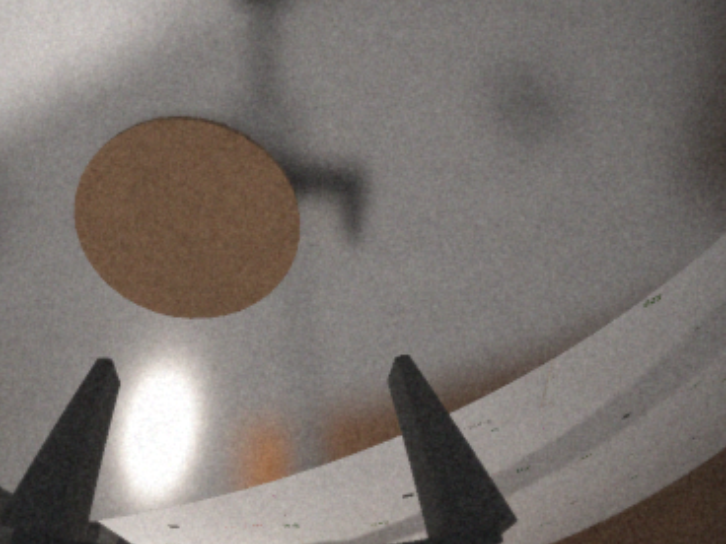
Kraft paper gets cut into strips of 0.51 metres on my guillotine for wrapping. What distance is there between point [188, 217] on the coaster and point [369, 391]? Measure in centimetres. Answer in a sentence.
My estimate is 13.5 centimetres.
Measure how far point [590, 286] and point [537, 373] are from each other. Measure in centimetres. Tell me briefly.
Roughly 6.6 centimetres.
